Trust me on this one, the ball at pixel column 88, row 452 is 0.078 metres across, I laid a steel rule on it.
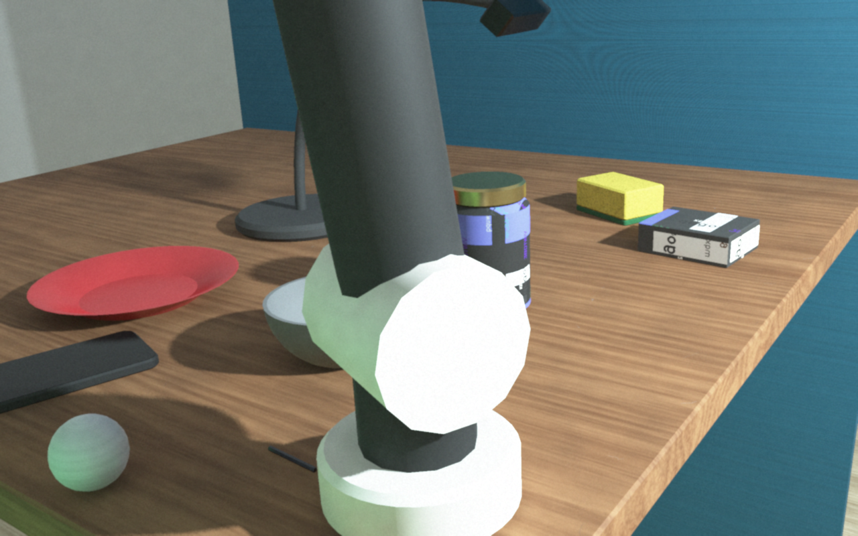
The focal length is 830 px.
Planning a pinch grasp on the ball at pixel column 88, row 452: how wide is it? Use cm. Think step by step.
Real size = 7.8 cm (given)
Answer: 7.8 cm
